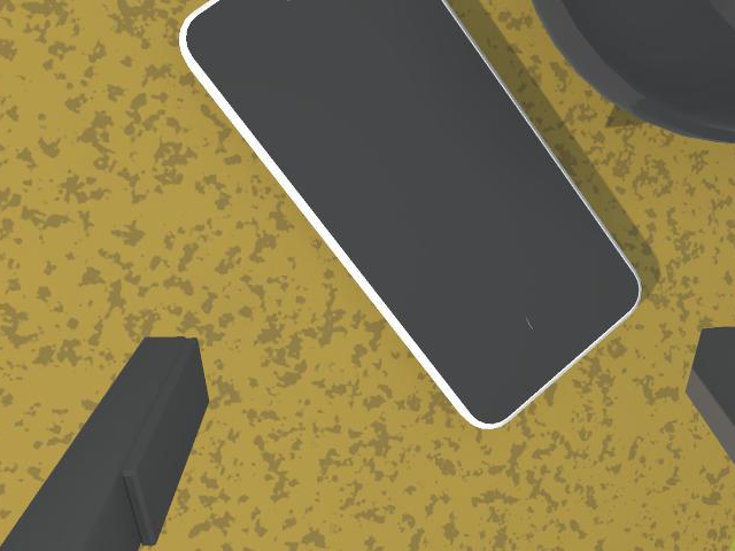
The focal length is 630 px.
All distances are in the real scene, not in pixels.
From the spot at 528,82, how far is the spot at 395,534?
roughly 5.8 in
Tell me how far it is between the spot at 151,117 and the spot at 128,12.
~1.2 in
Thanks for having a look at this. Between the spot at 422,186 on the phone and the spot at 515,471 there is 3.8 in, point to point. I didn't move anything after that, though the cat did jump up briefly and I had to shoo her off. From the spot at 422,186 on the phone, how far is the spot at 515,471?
It's 3.8 in, as stated.
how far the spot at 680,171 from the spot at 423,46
I get 3.9 in.
